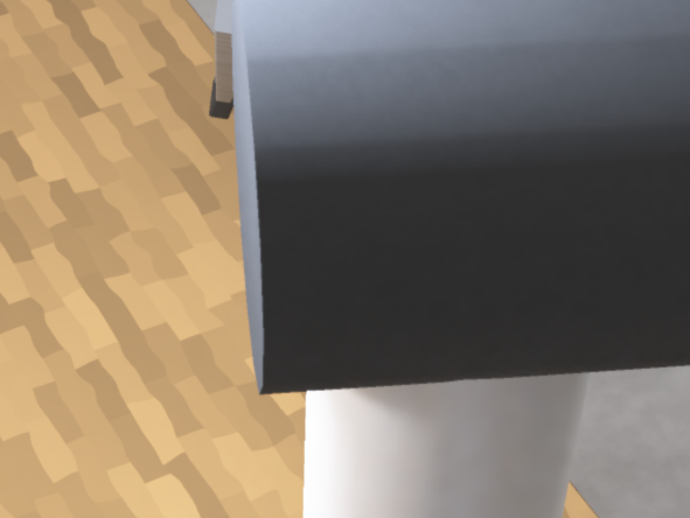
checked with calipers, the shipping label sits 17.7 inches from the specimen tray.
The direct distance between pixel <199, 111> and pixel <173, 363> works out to 8.5 inches.
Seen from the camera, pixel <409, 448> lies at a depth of 24.2 inches.
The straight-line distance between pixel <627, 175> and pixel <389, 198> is 2.2 inches.
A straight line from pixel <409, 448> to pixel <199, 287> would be 25.8 inches long.
